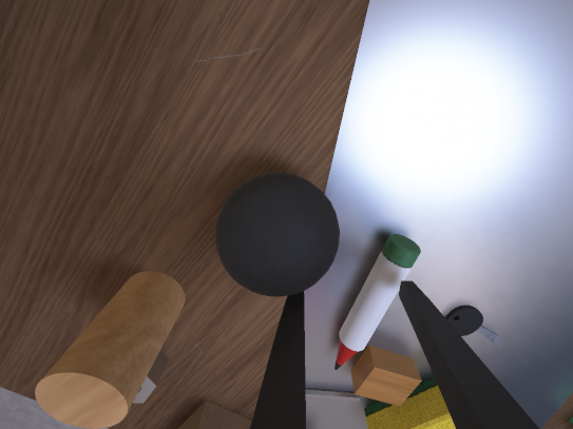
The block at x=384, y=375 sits 0.192 m from the camera.
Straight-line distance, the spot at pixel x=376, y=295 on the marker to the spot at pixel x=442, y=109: 0.105 m.
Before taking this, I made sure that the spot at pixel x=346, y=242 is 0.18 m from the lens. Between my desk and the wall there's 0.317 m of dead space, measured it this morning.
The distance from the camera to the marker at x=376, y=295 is 0.173 m.
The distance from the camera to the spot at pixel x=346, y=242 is 0.18 m.
